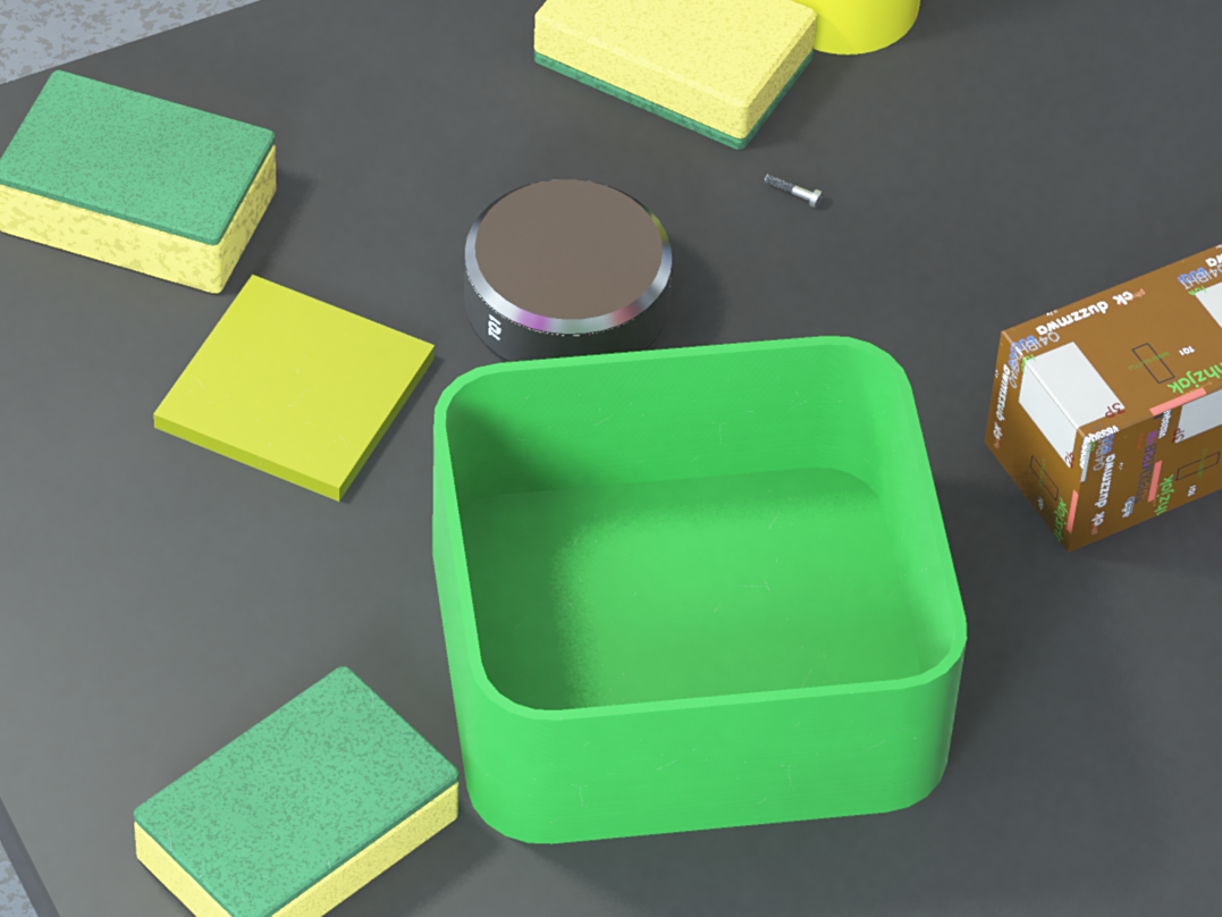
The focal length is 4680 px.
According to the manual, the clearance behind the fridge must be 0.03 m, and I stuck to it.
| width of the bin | 0.2 m |
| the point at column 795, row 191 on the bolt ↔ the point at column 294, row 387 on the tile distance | 0.24 m |
